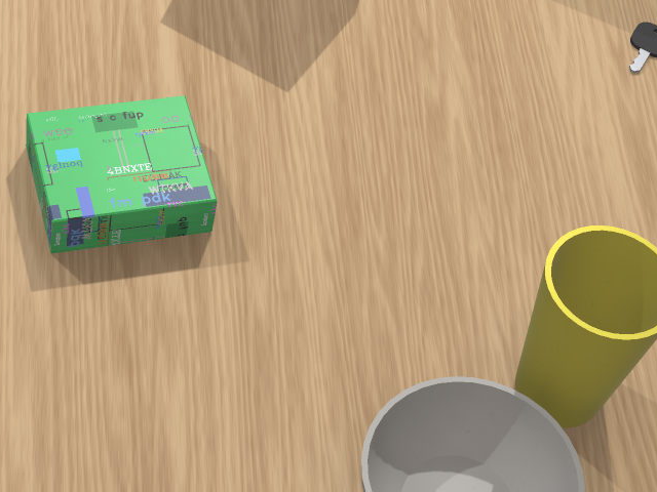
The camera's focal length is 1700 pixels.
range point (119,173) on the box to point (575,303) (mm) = 247
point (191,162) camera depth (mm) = 906
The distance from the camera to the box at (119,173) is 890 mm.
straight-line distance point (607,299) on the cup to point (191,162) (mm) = 229
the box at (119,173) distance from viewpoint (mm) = 890
